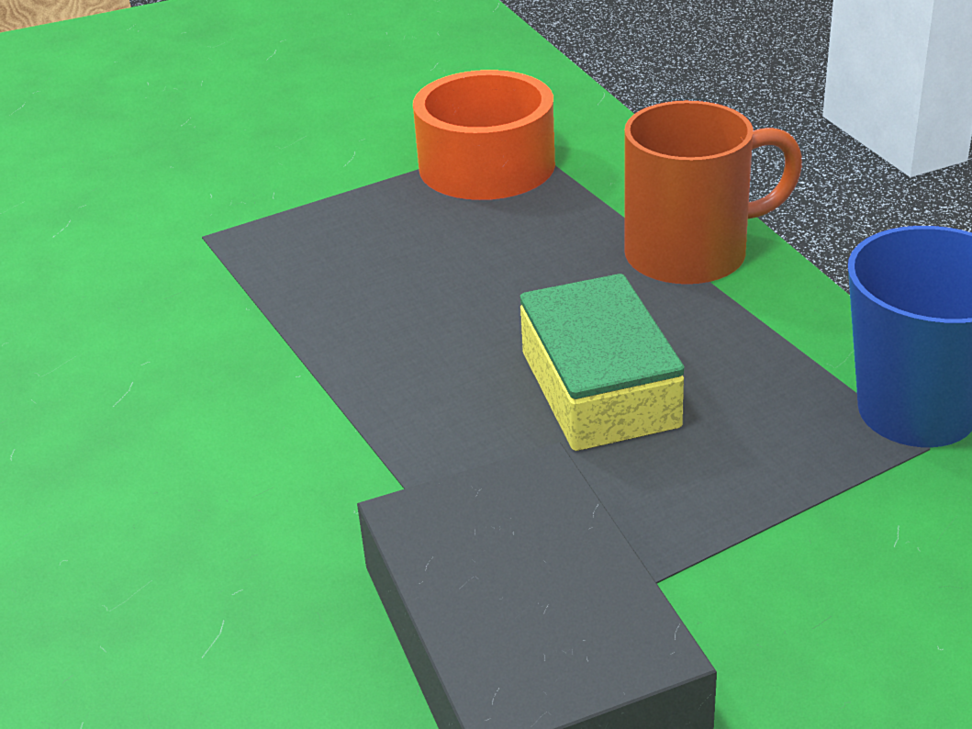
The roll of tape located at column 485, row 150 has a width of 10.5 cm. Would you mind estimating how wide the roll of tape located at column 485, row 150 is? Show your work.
Actual size: about 10.5 cm (from the question)
So the width is 10.5 cm.
